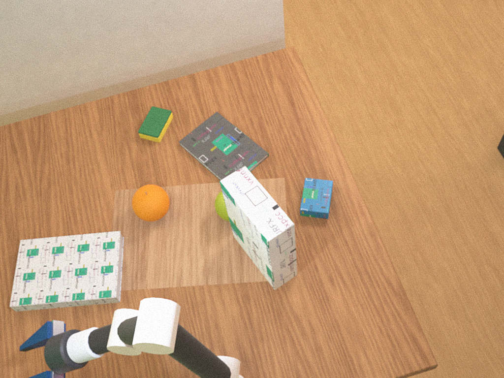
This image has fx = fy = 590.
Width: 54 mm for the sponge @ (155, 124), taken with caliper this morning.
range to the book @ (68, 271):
1109 mm.
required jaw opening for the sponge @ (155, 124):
54 mm.
